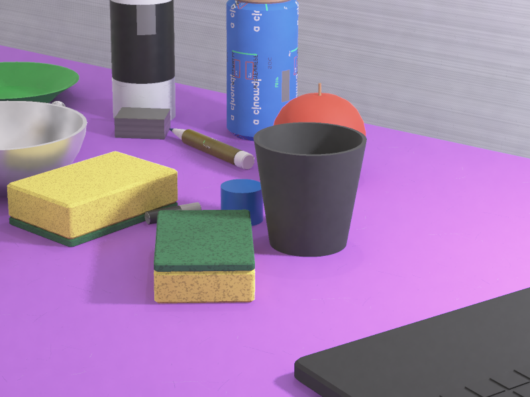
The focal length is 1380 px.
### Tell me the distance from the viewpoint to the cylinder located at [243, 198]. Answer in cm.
~104.2 cm

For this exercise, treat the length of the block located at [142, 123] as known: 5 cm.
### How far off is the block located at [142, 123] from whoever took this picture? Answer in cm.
~124.4 cm

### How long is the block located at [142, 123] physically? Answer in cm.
5 cm

